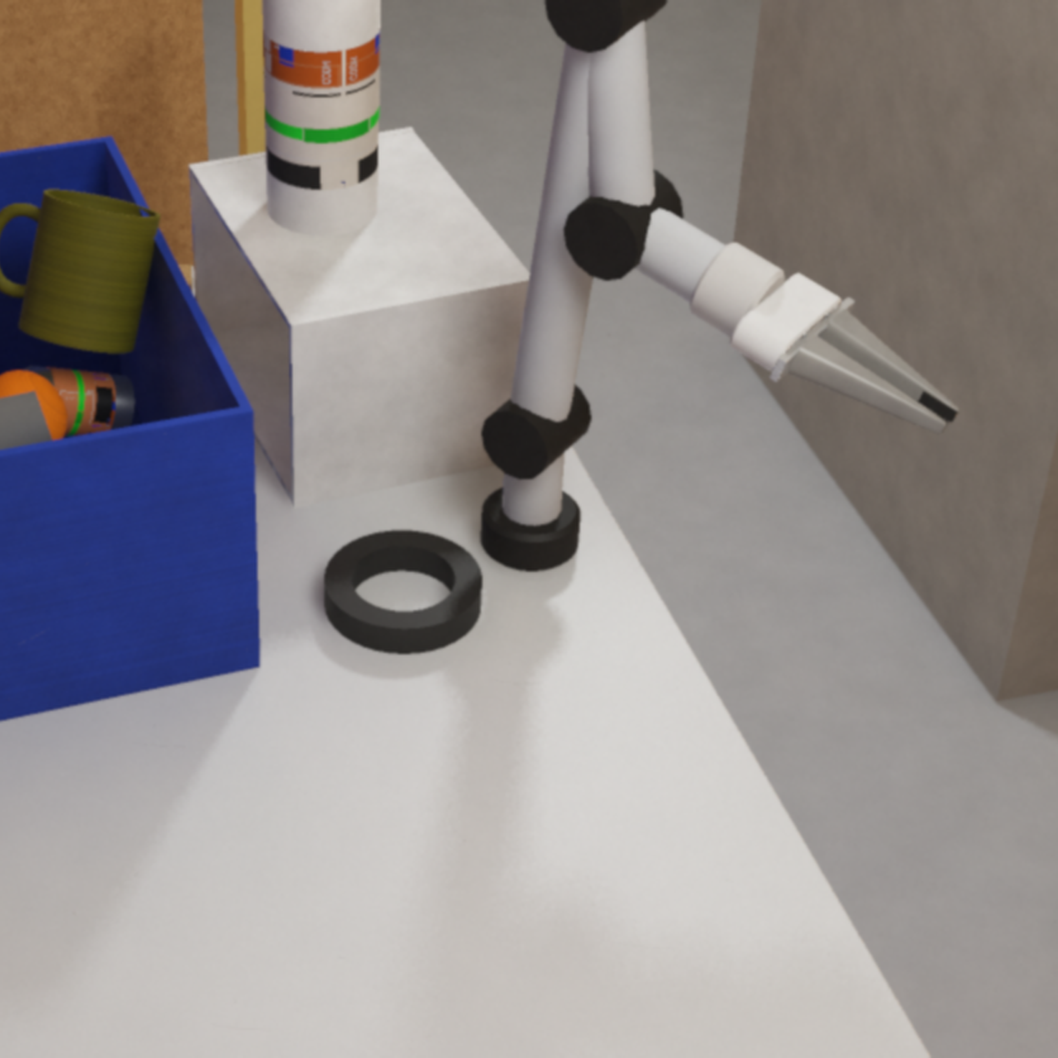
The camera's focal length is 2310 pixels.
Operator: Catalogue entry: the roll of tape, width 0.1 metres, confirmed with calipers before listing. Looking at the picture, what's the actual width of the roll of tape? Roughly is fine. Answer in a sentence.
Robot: Measured across, the roll of tape comes to 0.1 metres.
